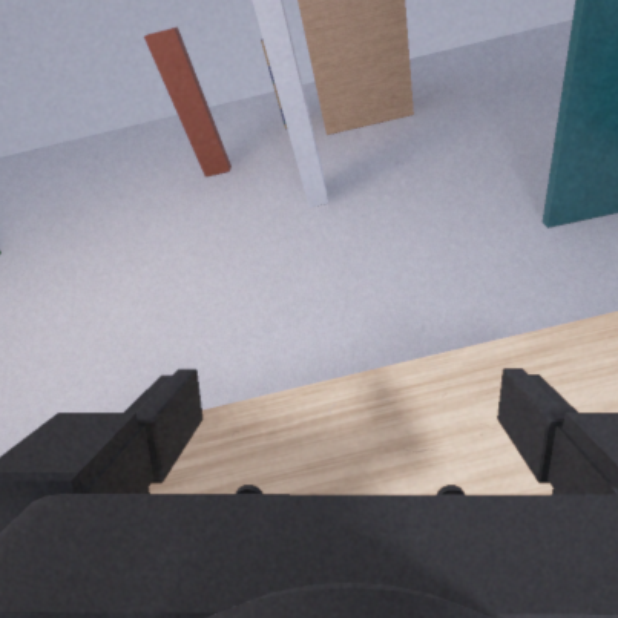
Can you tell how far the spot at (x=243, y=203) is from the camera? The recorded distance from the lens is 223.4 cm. 223.4 cm
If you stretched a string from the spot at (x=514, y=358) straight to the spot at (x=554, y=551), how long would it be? 18.6 cm
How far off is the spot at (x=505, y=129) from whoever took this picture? 216.1 cm
